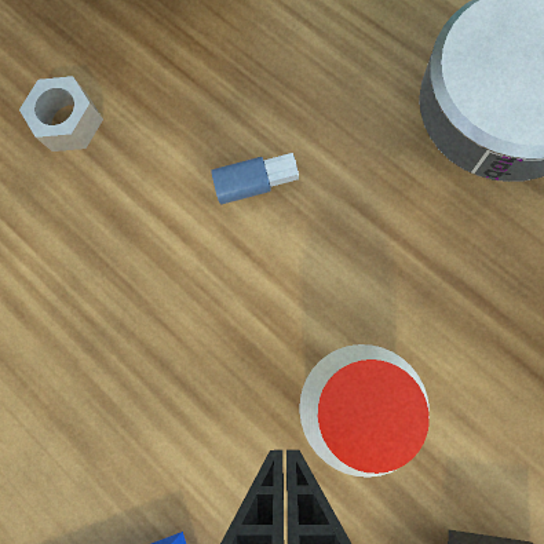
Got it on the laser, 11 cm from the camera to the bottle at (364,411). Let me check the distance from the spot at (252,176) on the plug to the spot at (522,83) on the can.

10 cm

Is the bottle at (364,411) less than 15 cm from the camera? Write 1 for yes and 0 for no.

1

